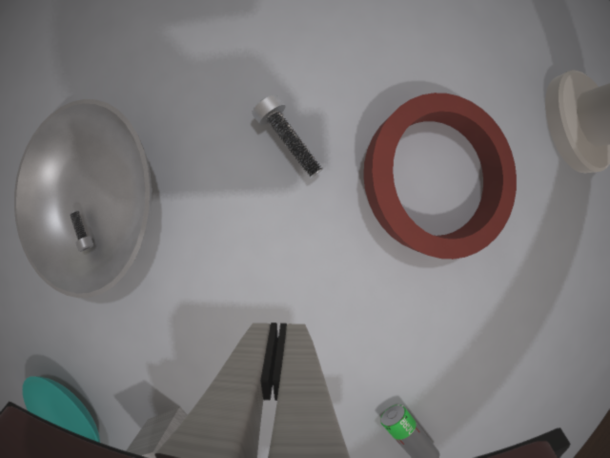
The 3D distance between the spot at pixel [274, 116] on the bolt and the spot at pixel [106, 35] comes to 16.9 cm.
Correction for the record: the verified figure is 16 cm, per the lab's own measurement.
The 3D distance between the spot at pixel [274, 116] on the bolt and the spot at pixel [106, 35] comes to 16 cm.
